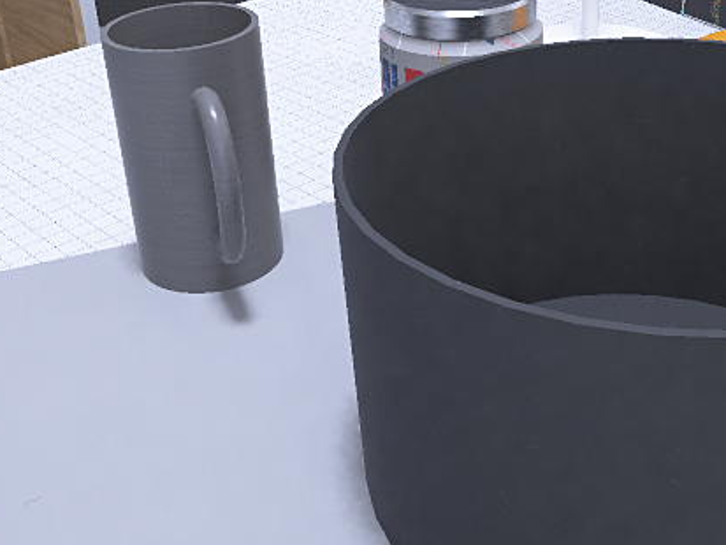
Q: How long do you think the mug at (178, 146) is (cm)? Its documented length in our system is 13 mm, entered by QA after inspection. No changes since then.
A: It looks closer to 12.9 centimetres, so I'd double-check that 13 mm.
